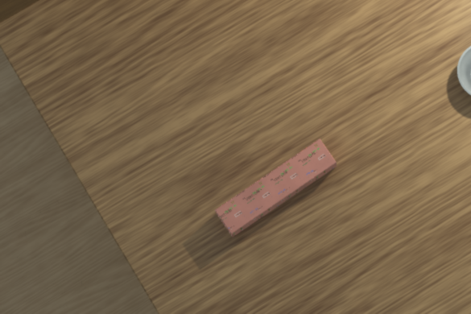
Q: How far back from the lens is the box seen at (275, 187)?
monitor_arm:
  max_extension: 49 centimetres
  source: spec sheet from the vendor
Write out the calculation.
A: Real size ≈ 4.7 cm
Endpoints: (267, 175), (285, 201)
Apparent size = √((285 - 267)² + (201 - 175)²) = 32 px
Focal length ≈ 2420 px
Distance from the camera = focal length · real size / apparent size = 2420 · 4.7 / 32 = 355.4 cm
